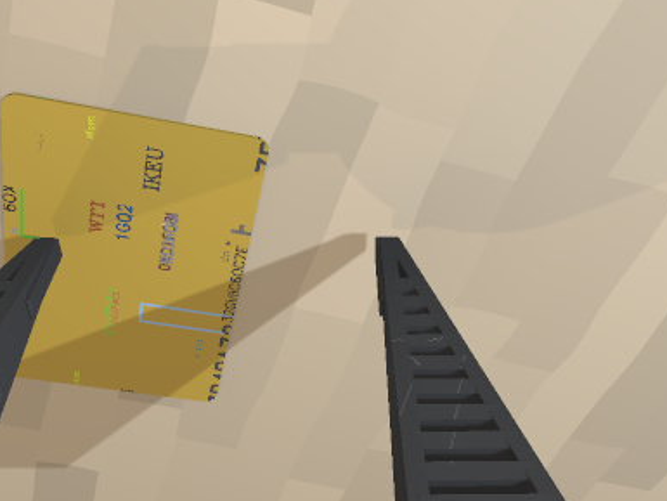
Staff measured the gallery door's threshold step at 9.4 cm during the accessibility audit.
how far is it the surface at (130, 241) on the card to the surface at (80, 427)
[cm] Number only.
7.2
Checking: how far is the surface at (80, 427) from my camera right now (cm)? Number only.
22.2
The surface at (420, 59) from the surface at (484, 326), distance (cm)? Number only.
7.8
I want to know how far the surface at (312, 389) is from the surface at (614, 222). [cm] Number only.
9
